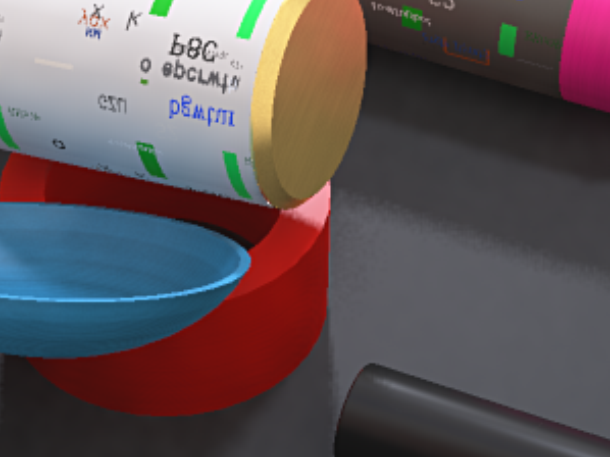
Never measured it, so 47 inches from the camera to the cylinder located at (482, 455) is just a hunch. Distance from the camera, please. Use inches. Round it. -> 35 inches.
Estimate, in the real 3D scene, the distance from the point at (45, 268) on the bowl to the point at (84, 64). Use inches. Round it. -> 3 inches.
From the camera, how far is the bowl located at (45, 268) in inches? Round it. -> 36 inches.
